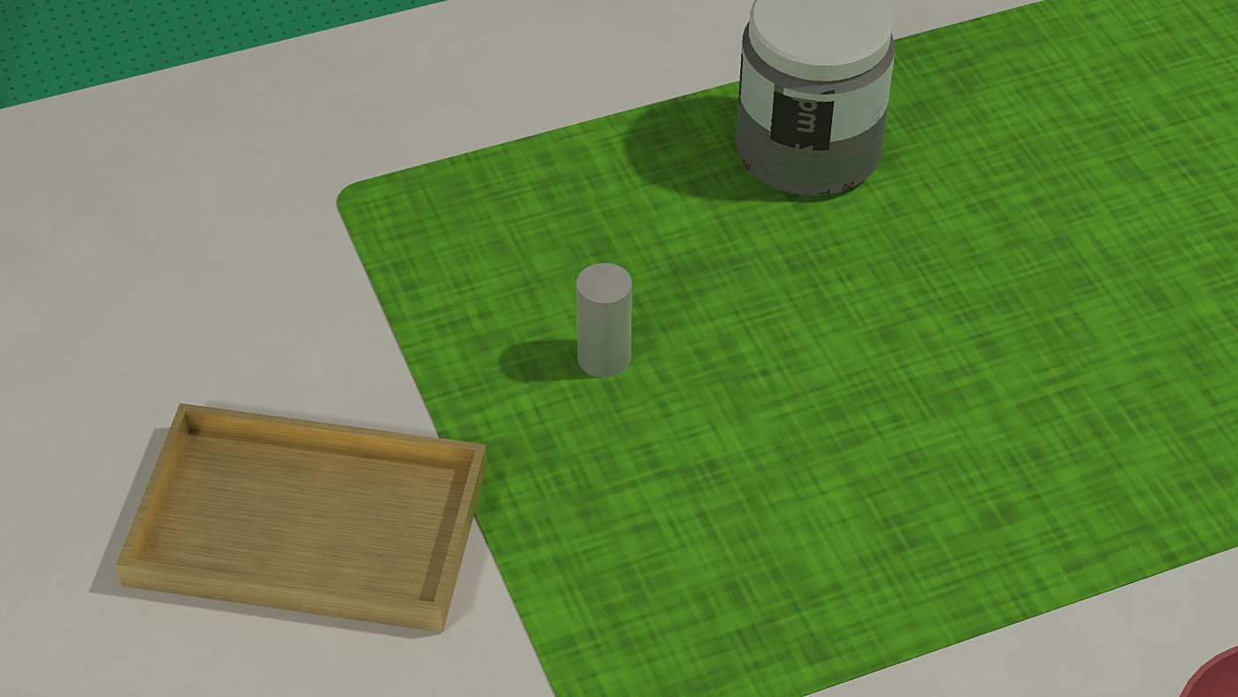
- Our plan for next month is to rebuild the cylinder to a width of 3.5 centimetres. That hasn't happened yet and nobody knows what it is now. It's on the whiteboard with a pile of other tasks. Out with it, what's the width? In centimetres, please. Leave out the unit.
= 2.8
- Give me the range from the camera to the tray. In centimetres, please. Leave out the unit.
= 111.3
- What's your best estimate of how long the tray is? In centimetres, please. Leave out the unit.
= 16.7
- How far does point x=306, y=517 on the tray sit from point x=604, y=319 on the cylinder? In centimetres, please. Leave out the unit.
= 18.5
